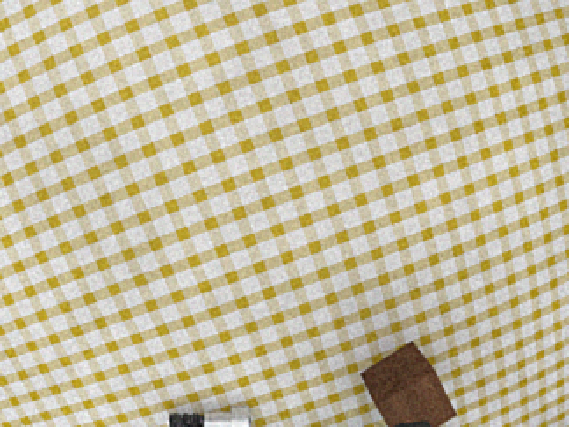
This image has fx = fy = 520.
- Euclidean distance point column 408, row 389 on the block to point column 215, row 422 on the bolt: 3.6in
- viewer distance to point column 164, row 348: 9.2in
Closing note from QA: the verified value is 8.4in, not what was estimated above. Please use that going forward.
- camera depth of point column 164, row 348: 8.4in
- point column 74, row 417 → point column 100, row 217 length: 3.9in
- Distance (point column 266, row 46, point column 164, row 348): 5.2in
